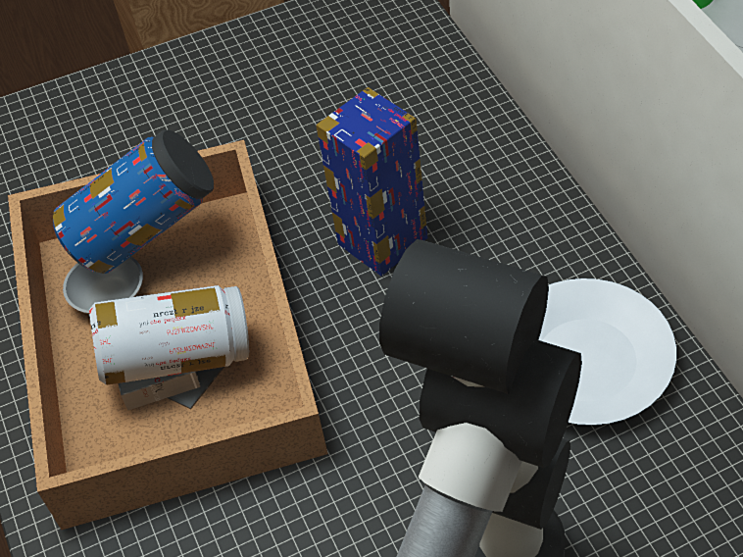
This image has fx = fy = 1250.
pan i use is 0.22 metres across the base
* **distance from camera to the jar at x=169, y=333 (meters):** 1.22
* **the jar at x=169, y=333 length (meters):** 0.14
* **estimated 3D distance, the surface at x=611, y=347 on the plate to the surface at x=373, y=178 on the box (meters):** 0.3
